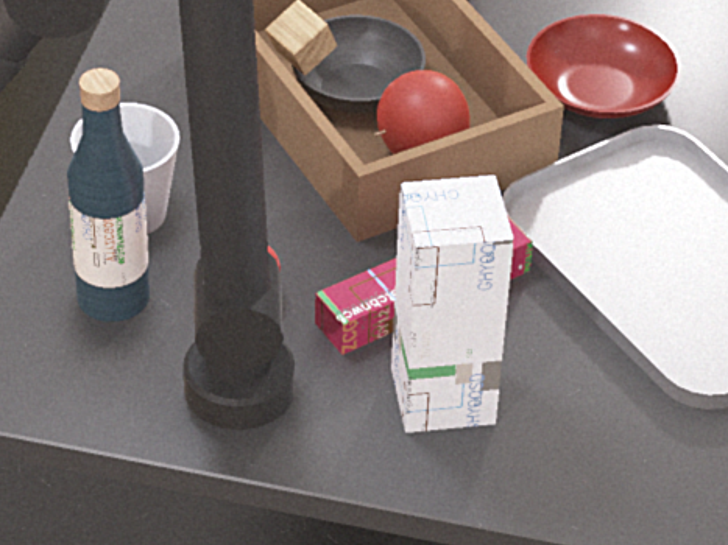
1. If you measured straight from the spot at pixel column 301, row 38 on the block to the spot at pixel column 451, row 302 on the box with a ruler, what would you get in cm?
41 centimeters.
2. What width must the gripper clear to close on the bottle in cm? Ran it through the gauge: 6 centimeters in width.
6 centimeters.
